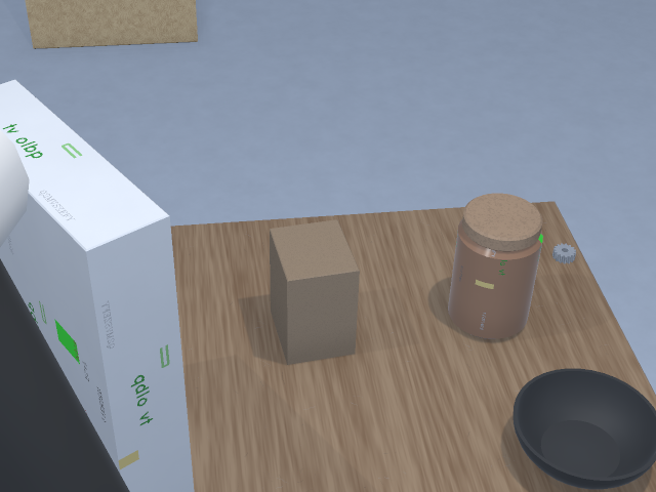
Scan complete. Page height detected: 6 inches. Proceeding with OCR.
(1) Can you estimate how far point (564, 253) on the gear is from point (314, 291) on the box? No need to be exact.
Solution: 12 inches
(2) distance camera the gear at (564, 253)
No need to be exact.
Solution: 41 inches
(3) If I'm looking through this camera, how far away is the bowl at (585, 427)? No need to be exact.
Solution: 34 inches
